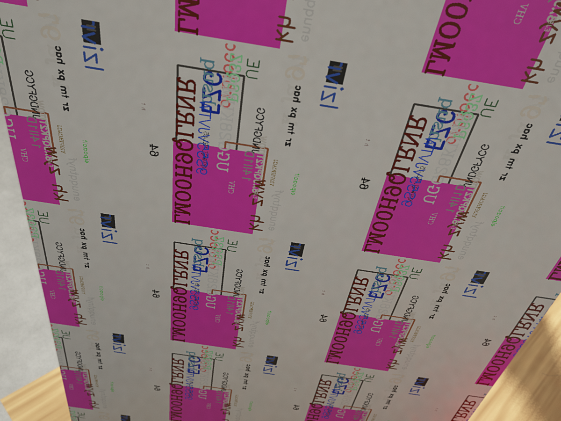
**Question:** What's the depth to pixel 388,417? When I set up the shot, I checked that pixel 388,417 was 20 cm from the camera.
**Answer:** The depth is 20 cm.

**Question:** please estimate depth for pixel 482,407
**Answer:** 28.1 cm from the camera.

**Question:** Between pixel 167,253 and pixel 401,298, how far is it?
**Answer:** I get 7.3 cm.

